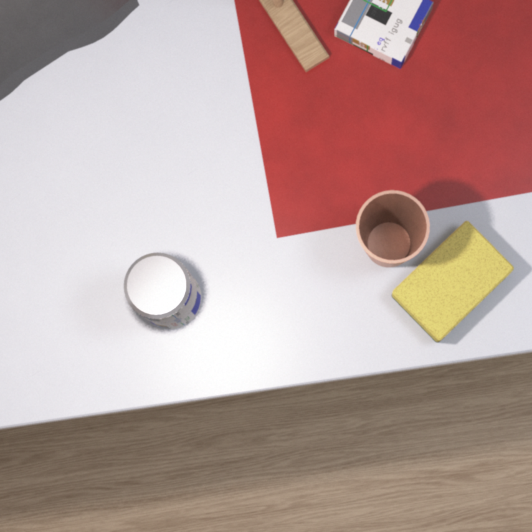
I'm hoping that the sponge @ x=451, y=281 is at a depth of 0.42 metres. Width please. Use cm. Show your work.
Depth ~ 147.4 cm
Edges: (428, 256), (476, 306)
Size in the image = sqrt((476 - 428)**2 + (306 - 256)**2) = 69 px
Focal length ~ 1410 px
True size = depth * size in the image / focal length = 147.4 * 69 / 1410 = 7.2 cm
